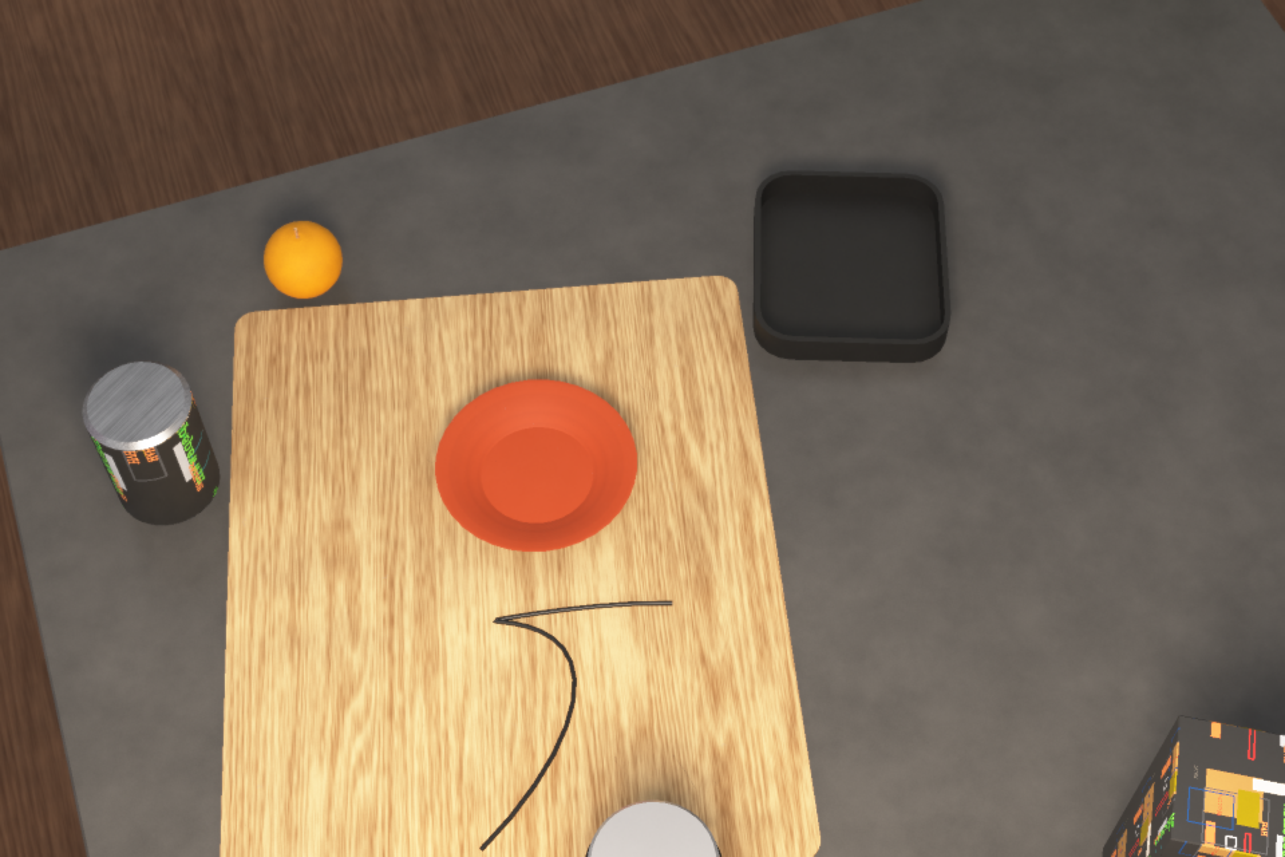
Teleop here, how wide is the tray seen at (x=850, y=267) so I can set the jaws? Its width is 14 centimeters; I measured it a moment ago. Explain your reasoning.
Physical size = 14.0 cm, as given
Answer: 14.0 cm
